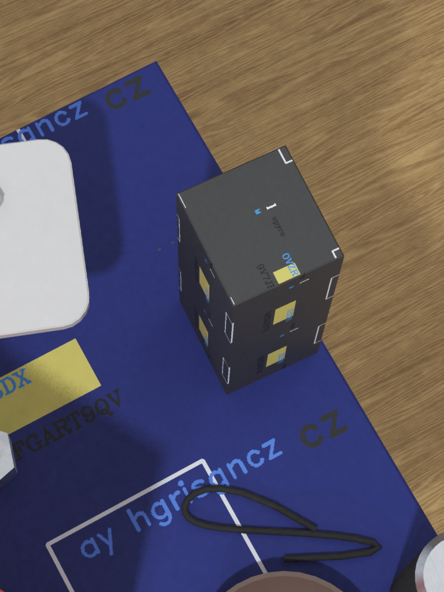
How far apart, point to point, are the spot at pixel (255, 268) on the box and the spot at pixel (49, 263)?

~13.4 cm.

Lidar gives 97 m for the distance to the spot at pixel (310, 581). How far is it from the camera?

That 97 m doesn't fit this picture. I'd estimate 97.3 cm.

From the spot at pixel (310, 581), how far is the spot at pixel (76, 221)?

~26.1 cm.

